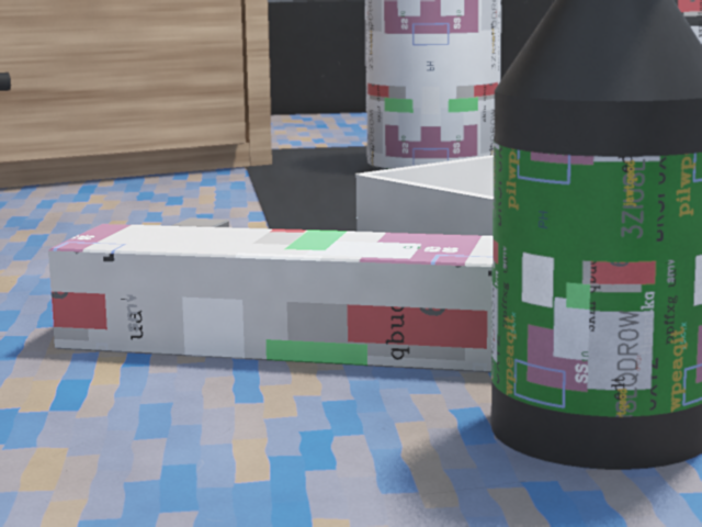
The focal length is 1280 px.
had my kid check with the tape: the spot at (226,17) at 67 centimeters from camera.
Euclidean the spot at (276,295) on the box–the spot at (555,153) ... 11 centimeters.
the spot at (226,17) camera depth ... 67 centimeters.
